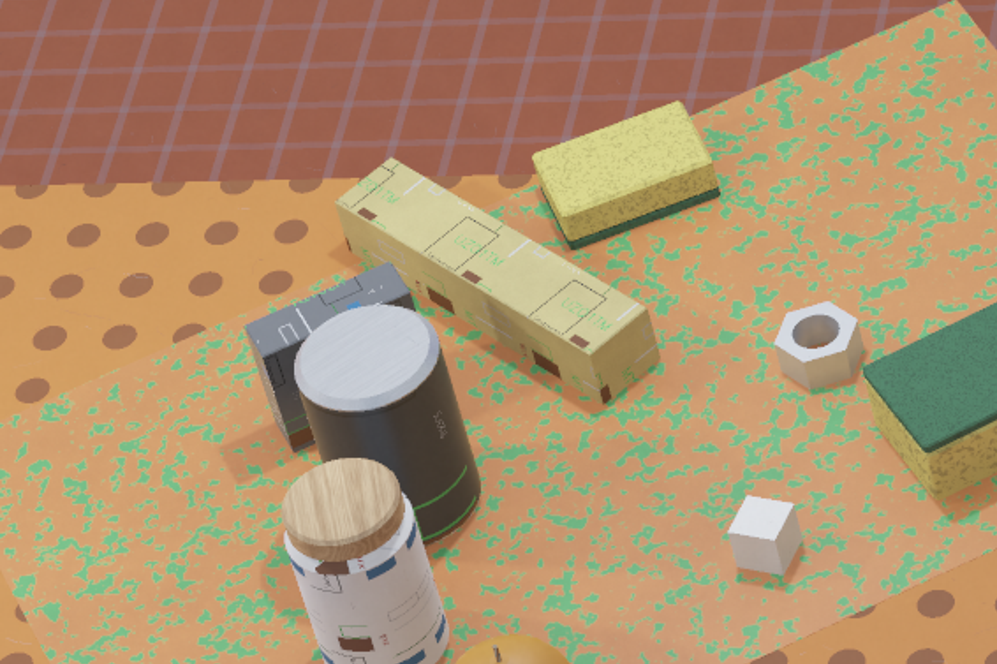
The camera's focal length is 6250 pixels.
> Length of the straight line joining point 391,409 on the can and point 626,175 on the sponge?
The Euclidean distance from point 391,409 on the can to point 626,175 on the sponge measures 0.26 m.
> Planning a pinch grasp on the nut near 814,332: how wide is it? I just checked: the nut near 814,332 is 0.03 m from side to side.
Width-wise, the nut near 814,332 comes in at 0.03 m.
